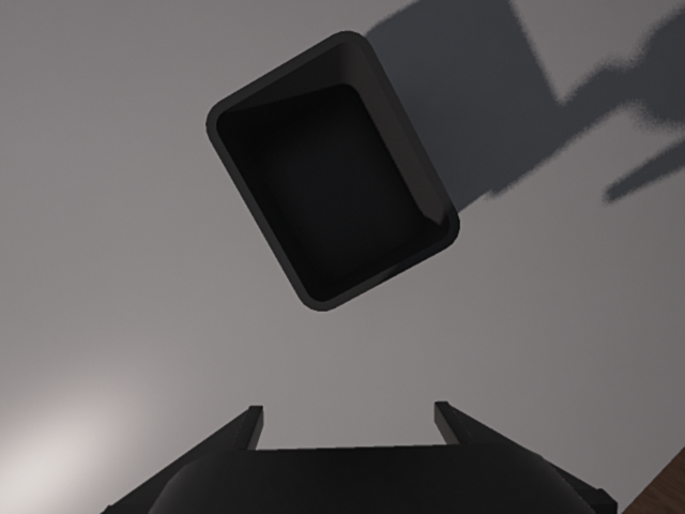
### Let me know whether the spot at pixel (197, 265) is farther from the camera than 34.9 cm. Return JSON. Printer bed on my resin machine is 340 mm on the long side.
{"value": false}

